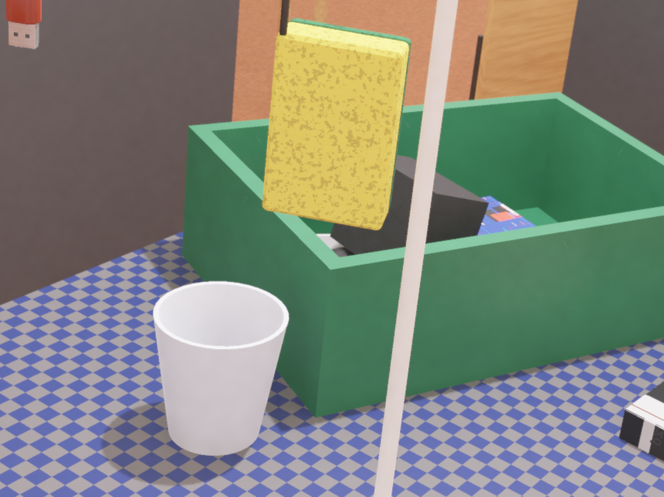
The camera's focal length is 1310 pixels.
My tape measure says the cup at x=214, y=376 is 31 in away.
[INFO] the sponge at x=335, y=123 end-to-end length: 3.3 in
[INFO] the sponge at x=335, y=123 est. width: 2.2 in
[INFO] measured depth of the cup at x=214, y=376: 31 in
